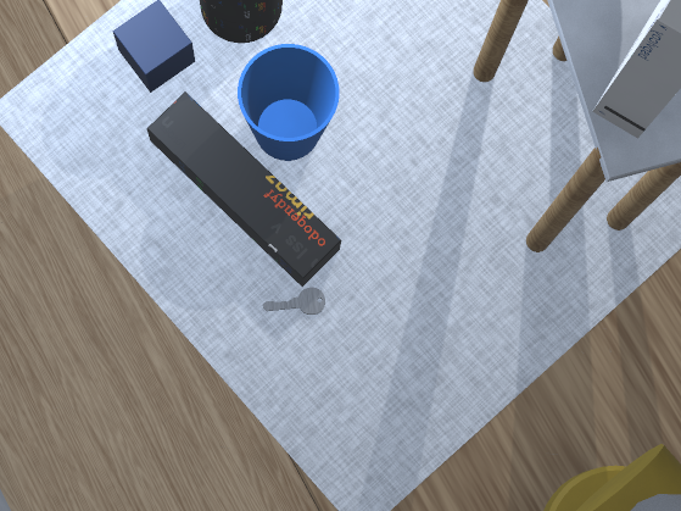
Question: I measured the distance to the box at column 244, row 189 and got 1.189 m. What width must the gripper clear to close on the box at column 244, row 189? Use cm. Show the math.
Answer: Depth = 118.9 cm (your figure)
Edges: (223, 209), (263, 167)
Apparent size = √((263 − 223)² + (209 − 167)²) = 58 px
Focal length ≈ 1440 px
True size = depth × apparent size ÷ focal length = 118.9 × 58 ÷ 1440 = 4.8 cm
